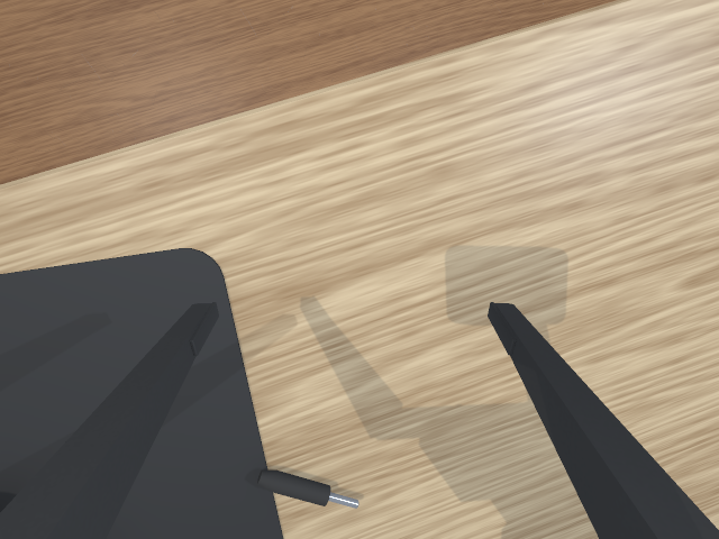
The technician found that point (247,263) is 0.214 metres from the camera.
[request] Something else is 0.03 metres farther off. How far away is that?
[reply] 0.244 metres.
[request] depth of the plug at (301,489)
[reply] 0.239 metres.
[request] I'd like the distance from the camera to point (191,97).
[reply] 0.914 metres.
